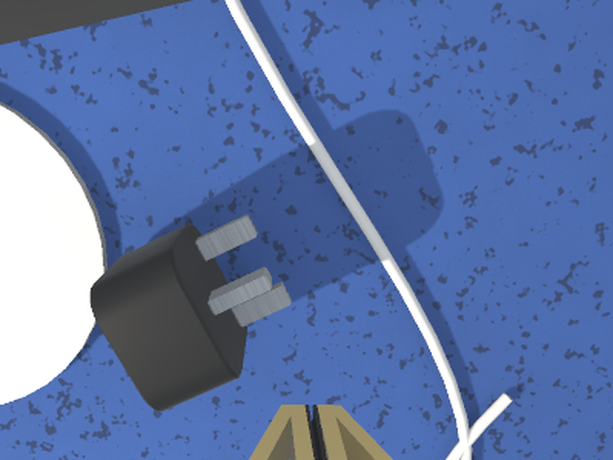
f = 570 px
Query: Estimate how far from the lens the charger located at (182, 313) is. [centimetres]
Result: about 13.1 centimetres
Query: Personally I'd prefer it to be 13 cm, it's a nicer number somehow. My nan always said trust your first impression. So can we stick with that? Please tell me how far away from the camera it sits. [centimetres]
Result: about 13.1 centimetres
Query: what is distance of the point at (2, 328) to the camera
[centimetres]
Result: about 17 centimetres
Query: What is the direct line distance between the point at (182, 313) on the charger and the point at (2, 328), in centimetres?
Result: about 7.7 centimetres
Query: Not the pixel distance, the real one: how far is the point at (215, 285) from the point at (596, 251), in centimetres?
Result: about 11.4 centimetres
